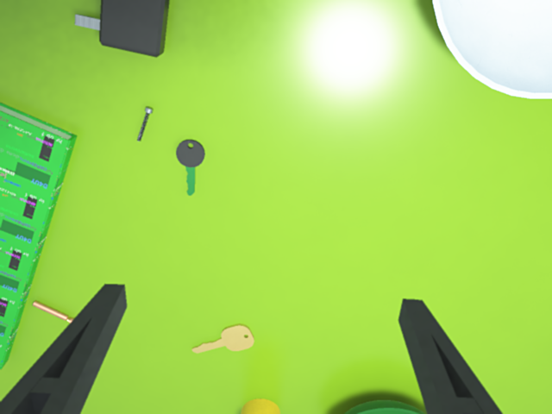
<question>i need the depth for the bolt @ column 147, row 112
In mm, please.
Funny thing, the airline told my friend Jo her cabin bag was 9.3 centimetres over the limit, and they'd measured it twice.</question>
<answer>335 millimetres</answer>
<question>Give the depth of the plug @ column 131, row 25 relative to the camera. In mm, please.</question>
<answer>300 millimetres</answer>
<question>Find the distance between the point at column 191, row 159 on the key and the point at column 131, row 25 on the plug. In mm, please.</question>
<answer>98 millimetres</answer>
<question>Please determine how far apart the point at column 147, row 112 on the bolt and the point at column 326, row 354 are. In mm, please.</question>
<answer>257 millimetres</answer>
